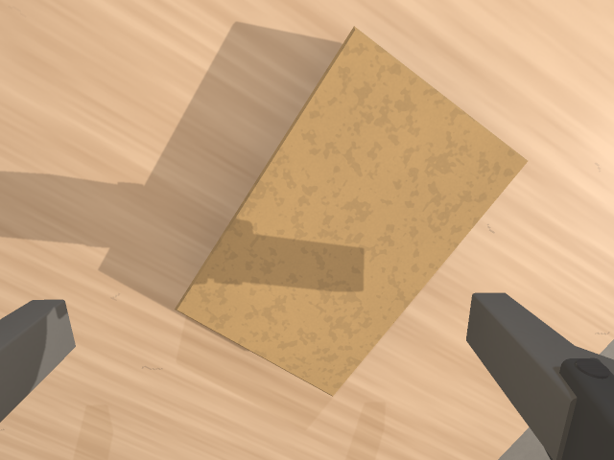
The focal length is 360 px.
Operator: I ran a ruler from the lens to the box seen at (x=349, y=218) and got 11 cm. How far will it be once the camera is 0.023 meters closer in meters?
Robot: 0.087 meters
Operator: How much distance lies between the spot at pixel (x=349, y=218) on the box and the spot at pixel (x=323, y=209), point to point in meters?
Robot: roughly 0.008 meters
